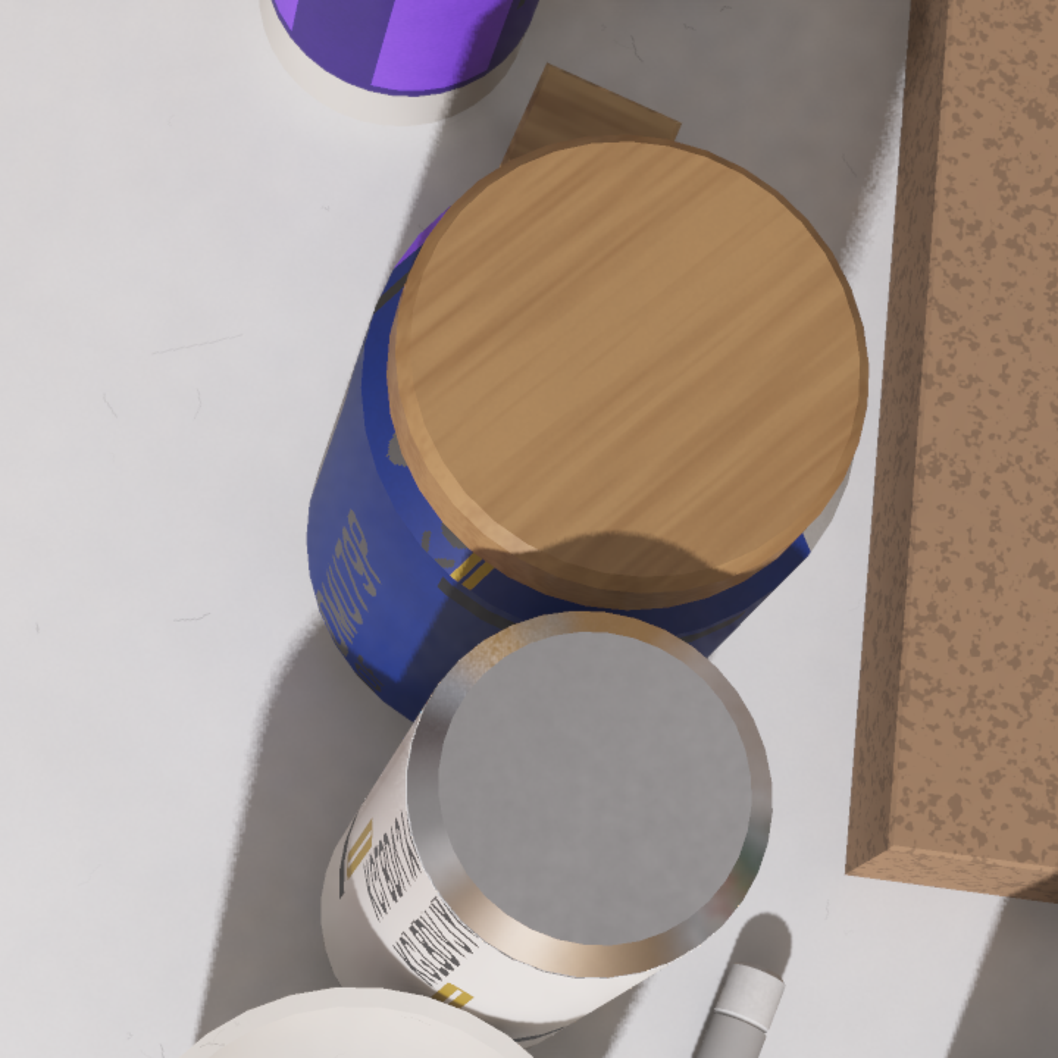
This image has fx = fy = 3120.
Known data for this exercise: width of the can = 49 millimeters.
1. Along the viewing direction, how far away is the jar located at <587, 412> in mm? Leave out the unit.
453
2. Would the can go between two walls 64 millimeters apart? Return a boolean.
true
